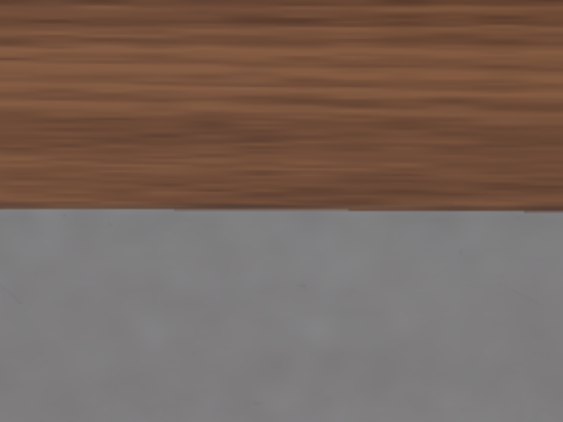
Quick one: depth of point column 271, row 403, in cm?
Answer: 93.6
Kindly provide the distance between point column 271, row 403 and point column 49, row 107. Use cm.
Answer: 68.5
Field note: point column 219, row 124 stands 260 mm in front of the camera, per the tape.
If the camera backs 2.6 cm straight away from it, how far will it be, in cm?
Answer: 28.6
